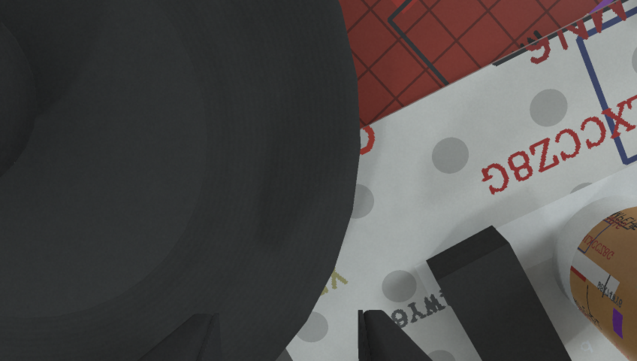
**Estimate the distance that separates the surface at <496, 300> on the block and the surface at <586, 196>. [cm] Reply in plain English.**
From the surface at <496, 300> on the block to the surface at <586, 196> it is 5.3 centimetres.

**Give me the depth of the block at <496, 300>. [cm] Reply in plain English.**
In camera coordinates, the block at <496, 300> has a depth of 19.1 centimetres.

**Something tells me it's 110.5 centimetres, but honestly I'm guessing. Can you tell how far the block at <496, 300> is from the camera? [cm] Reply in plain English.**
The block at <496, 300> sits 19.1 centimetres from the camera.

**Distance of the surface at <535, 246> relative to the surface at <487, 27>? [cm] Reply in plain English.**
Going straight from the surface at <487, 27> to the surface at <535, 246> covers 8.4 centimetres.

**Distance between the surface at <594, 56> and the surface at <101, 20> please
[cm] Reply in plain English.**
Going straight from the surface at <594, 56> to the surface at <101, 20> covers 17.2 centimetres.

